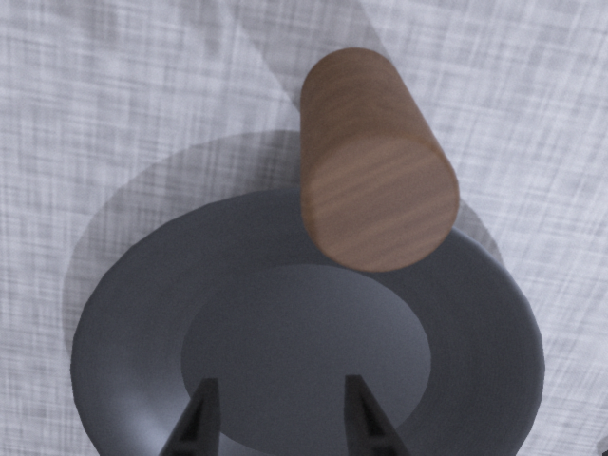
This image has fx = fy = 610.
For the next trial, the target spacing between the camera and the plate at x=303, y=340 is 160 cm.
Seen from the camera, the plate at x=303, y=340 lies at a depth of 24.9 cm.
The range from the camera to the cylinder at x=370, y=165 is 12.9 cm.
